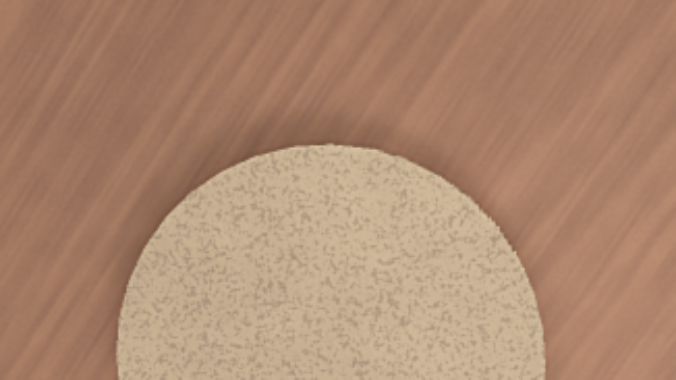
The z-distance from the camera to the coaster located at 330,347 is 0.18 m.
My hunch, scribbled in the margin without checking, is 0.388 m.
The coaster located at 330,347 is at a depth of 0.18 m.
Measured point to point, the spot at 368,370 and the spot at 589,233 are 0.056 m apart.
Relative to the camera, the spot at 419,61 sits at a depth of 0.175 m.
